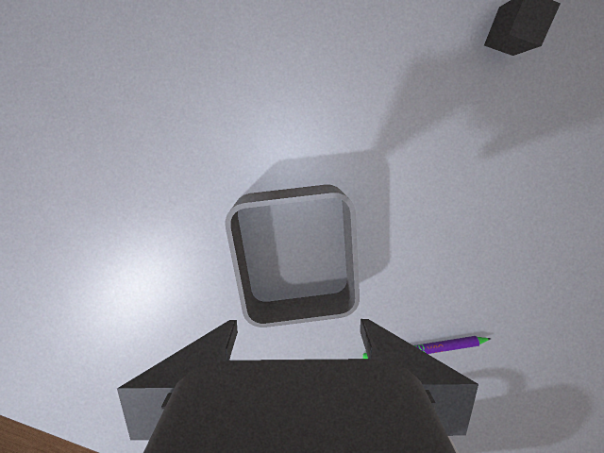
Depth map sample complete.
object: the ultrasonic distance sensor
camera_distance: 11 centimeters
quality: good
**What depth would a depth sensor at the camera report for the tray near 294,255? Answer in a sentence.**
The camera is 23.6 centimeters from the tray near 294,255.

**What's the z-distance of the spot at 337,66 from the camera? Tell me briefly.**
Somewhere near 19.7 centimeters.

